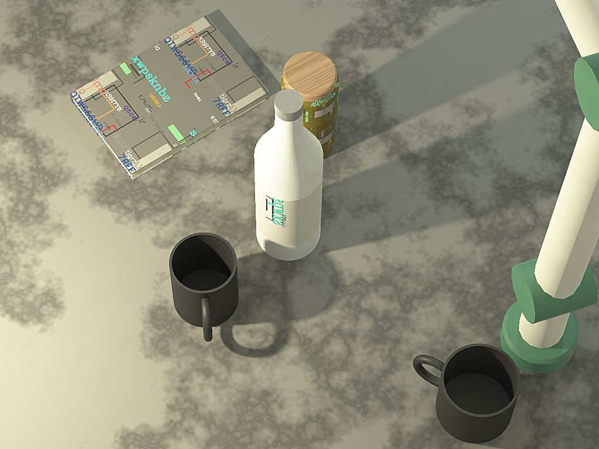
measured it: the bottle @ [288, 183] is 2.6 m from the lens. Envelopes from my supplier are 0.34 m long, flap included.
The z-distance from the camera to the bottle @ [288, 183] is 2.6 m.
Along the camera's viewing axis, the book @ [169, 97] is 2.92 m out.
